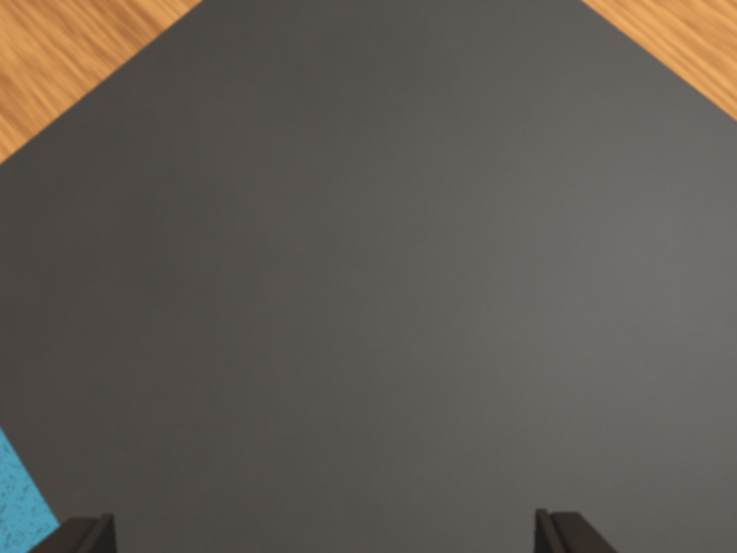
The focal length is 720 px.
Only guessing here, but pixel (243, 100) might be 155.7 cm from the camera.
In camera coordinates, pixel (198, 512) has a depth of 23.1 cm.
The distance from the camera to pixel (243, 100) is 27.3 cm.
